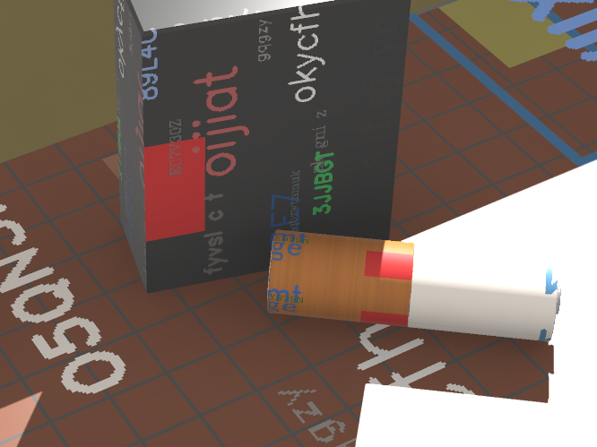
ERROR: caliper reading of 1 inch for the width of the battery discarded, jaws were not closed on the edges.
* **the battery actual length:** 2.8 inches
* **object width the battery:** 0.8 inches
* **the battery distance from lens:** 17.8 inches
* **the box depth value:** 17.5 inches
